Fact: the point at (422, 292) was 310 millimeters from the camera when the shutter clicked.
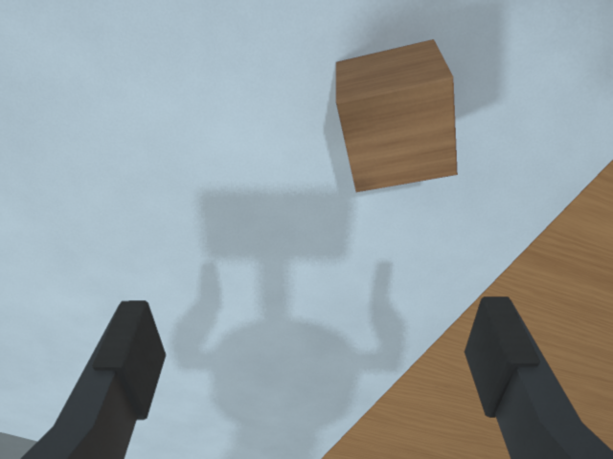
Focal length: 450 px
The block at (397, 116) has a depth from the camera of 178 millimeters.
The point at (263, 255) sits 294 millimeters from the camera.
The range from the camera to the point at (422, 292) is 310 millimeters.
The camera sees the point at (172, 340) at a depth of 362 millimeters.
